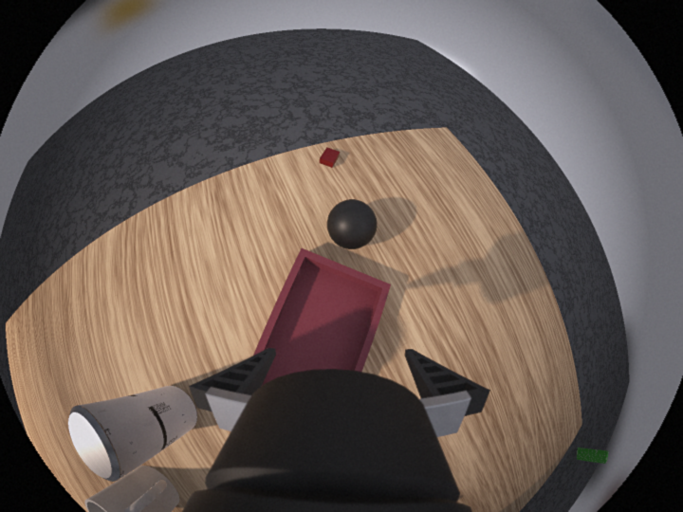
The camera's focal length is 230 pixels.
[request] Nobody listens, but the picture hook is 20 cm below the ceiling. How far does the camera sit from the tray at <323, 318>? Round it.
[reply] Looks like 22 cm.
